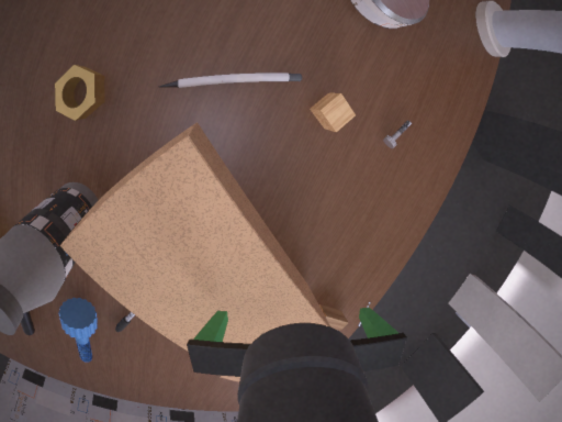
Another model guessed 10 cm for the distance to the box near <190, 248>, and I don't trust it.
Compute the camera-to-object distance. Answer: 13.8 cm
